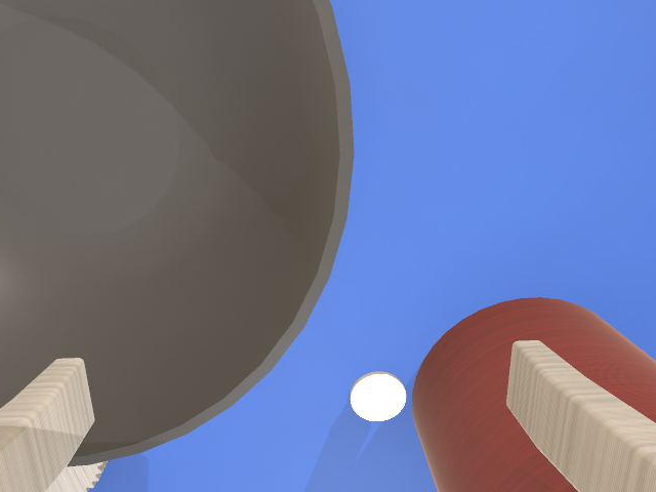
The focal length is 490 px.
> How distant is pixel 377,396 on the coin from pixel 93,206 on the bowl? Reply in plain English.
Just about 4.8 inches.
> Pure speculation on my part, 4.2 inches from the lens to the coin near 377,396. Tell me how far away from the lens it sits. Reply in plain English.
I'd estimate 7.3 inches.
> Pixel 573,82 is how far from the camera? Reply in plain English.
Looks like 6.1 inches.
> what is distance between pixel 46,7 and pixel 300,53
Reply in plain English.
Around 3.2 inches, point to point.
